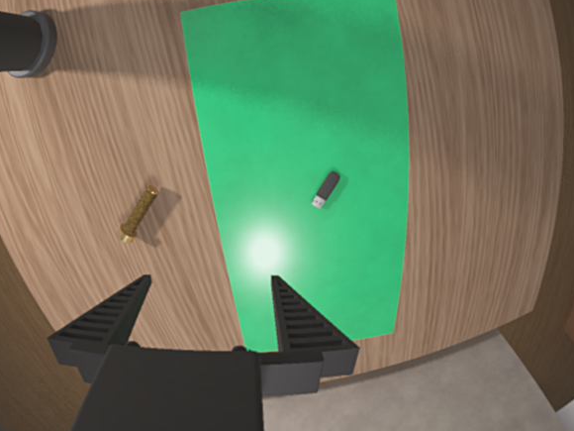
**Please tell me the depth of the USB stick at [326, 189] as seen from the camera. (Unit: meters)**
around 0.35 metres

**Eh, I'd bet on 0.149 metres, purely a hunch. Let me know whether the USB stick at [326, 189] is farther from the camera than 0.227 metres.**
yes

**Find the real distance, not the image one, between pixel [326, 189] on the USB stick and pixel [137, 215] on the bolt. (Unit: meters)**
around 0.224 metres

